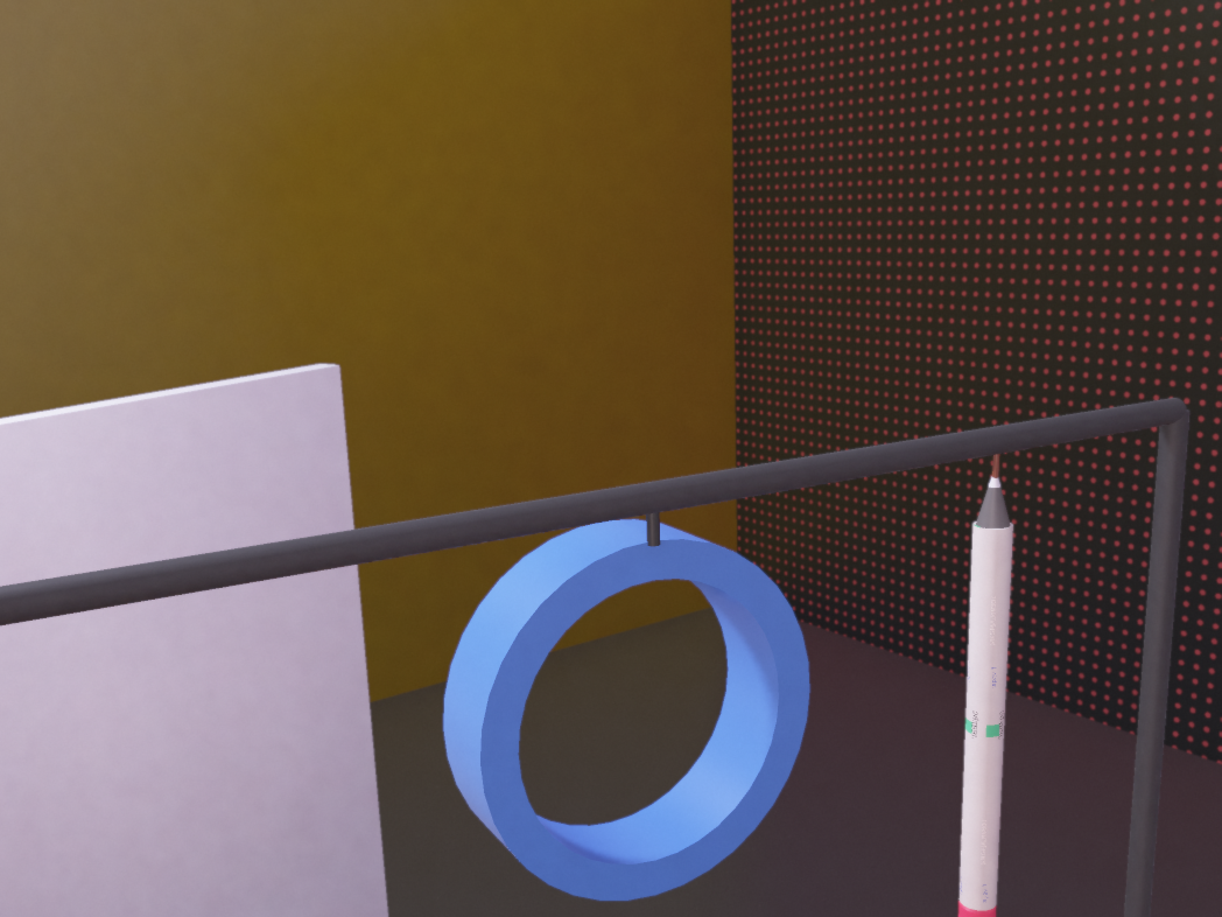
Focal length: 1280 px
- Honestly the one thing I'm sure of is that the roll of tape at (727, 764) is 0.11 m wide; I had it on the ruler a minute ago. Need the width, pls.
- 0.11 m
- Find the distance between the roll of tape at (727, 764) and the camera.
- 0.411 m
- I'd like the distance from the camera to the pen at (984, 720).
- 0.431 m
